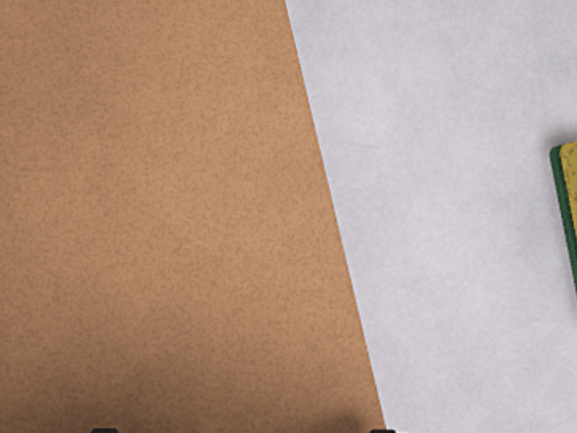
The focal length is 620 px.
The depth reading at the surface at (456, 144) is 25 cm.
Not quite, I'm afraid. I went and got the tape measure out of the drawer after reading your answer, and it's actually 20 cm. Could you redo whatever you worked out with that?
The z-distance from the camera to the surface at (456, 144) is 20 cm.
